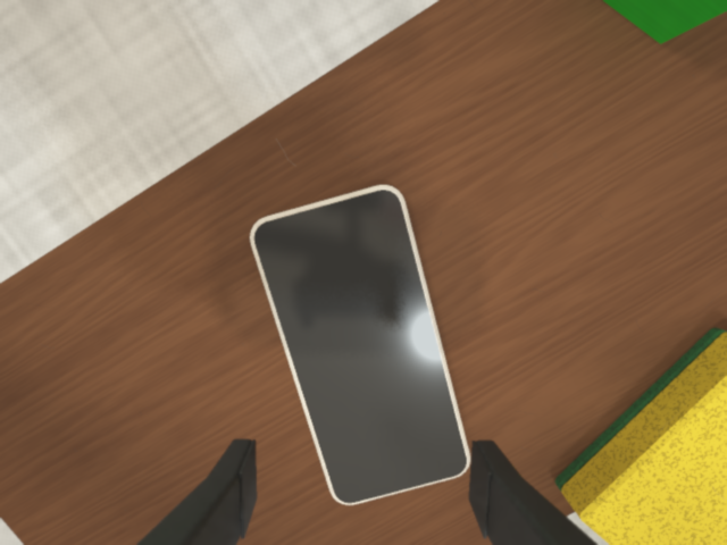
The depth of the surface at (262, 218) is 0.194 m.
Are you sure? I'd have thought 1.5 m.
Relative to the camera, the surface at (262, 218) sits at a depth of 0.194 m.
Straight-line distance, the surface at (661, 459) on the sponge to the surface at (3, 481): 0.309 m.
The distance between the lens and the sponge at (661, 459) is 0.194 m.
